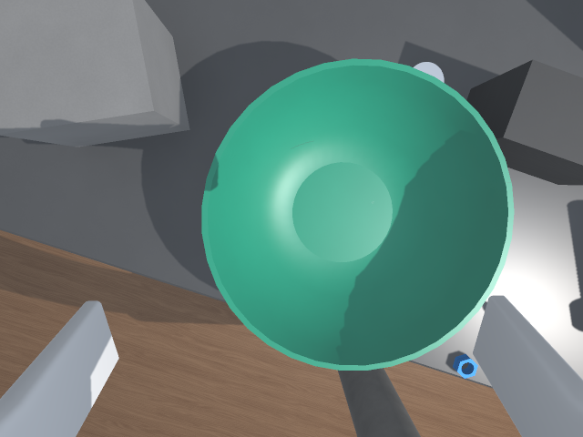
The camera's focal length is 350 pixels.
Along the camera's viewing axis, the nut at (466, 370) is 24.5 cm out.
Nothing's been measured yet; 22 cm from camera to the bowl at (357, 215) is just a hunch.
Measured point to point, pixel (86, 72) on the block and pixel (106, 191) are 8.8 cm apart.
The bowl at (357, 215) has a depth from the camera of 22.9 cm.
